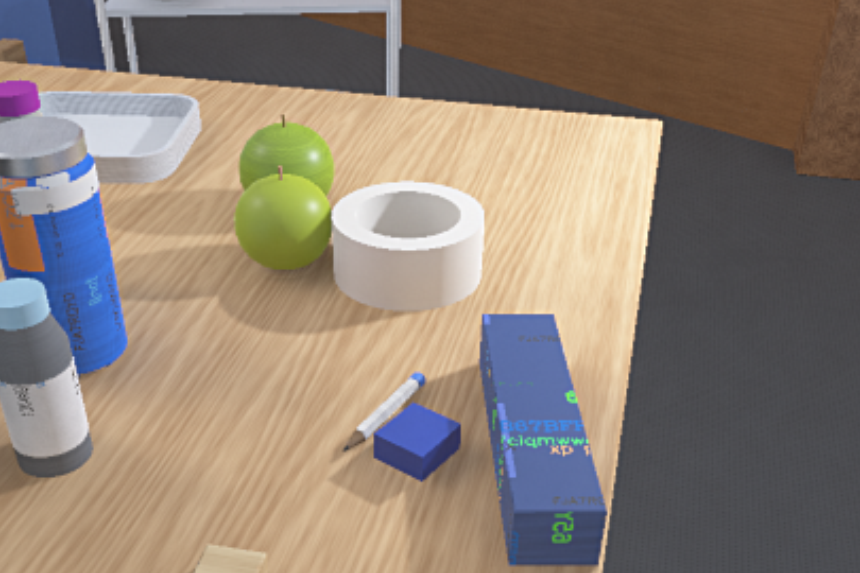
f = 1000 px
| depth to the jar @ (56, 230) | 574 millimeters. |
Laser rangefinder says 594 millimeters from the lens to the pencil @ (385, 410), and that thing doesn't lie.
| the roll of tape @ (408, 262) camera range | 678 millimeters. |
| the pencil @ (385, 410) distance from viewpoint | 594 millimeters. |
